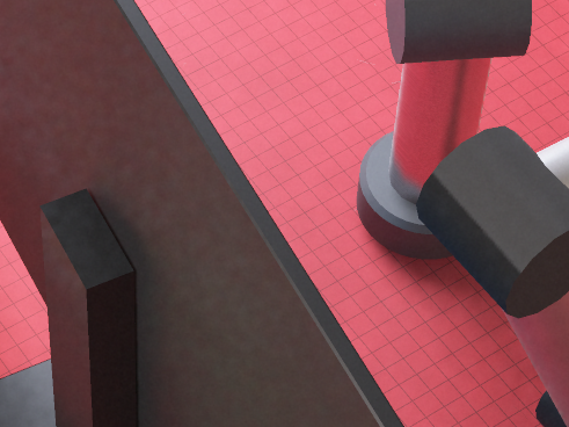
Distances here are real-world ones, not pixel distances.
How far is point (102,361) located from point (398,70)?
approx. 18.5 inches
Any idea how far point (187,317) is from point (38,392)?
approx. 13.7 inches
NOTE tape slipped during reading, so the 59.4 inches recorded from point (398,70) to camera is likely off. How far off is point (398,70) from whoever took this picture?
approx. 58.4 inches
